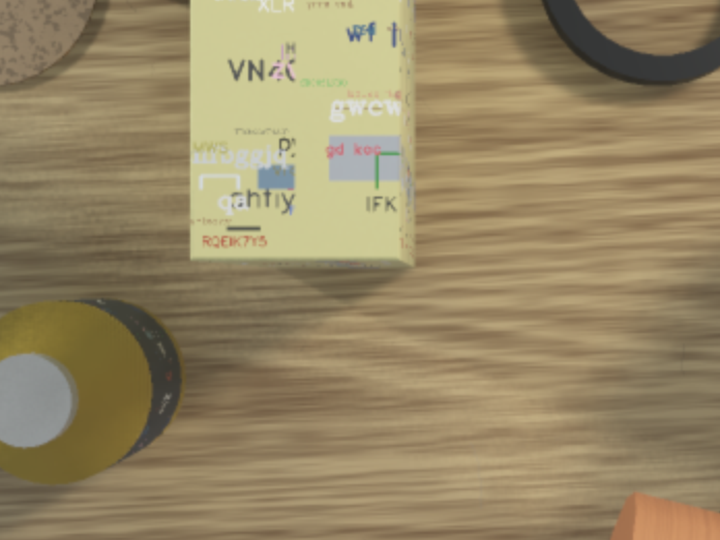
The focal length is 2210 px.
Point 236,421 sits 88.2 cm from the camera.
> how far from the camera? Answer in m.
0.882
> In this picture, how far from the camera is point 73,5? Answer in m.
0.881
